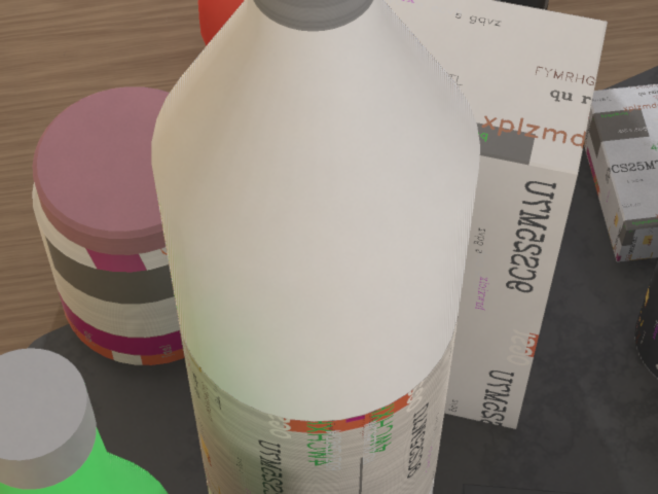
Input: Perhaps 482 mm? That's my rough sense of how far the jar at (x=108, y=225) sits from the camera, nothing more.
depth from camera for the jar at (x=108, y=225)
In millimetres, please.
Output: Seen from the camera, the jar at (x=108, y=225) lies at a depth of 540 mm.
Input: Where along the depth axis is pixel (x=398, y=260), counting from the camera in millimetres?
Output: Pixel (x=398, y=260) is at a depth of 373 mm.
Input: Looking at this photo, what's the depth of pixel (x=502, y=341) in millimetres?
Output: Measured from the camera, pixel (x=502, y=341) is 548 mm away.
